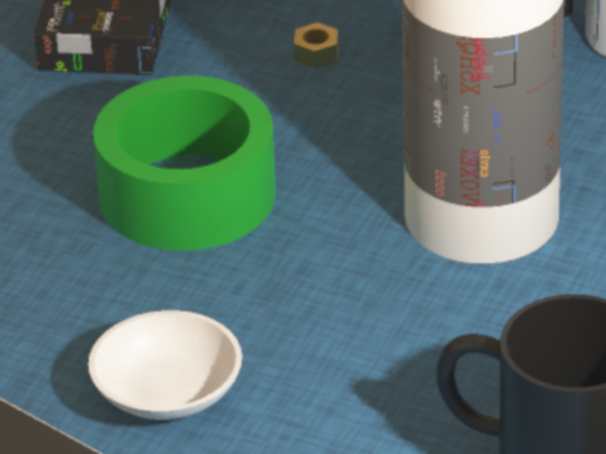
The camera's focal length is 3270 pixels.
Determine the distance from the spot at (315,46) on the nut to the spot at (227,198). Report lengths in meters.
about 0.18 m

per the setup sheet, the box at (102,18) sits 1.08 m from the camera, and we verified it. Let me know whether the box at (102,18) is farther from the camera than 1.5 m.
no

